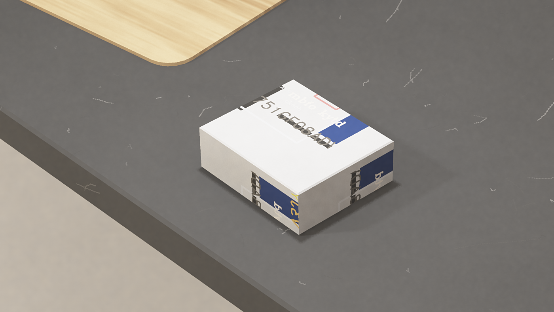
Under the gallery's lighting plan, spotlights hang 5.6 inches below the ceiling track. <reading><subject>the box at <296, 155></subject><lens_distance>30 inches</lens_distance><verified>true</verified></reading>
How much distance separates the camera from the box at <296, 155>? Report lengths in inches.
30 inches
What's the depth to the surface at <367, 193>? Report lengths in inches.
30.5 inches
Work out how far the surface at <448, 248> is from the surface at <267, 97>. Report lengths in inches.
5 inches
